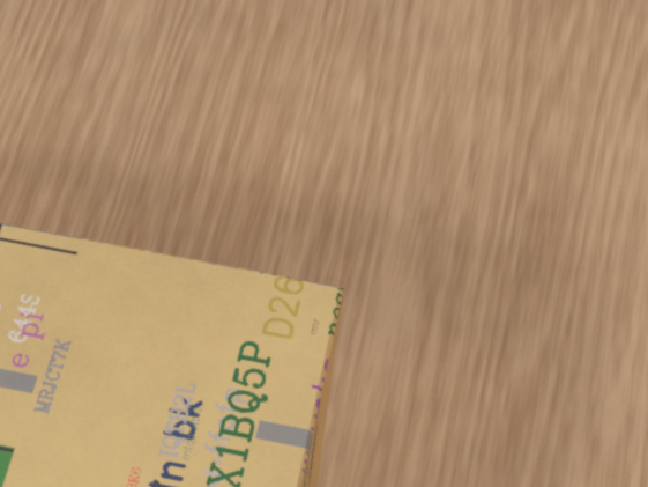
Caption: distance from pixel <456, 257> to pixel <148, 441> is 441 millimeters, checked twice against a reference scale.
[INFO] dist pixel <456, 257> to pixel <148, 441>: 441 millimeters
